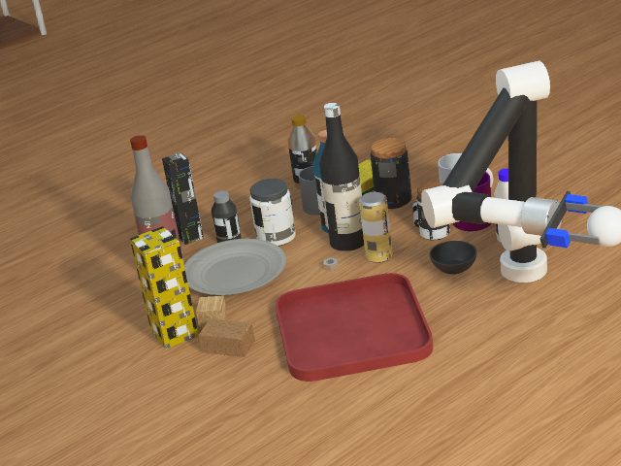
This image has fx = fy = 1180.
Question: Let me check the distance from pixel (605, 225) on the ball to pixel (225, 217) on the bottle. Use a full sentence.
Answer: The vector from pixel (605, 225) on the ball to pixel (225, 217) on the bottle has a length of 0.89 meters.

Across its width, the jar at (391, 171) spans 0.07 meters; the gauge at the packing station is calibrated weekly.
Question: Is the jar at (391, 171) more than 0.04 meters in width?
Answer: Yes.

